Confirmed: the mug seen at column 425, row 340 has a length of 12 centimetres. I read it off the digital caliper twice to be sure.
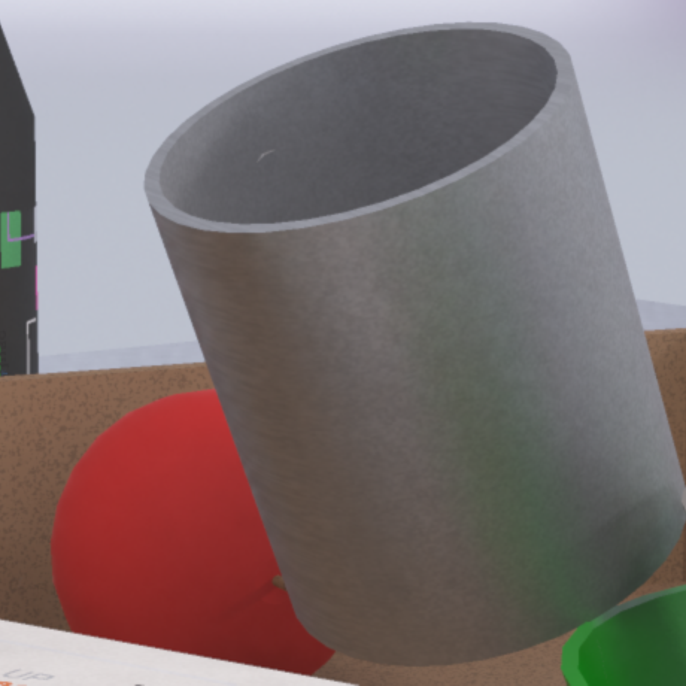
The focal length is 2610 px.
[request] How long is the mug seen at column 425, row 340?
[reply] 12 centimetres.
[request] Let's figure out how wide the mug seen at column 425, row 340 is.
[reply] 7.7 centimetres.
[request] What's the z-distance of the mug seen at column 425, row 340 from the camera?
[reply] 44.1 centimetres.
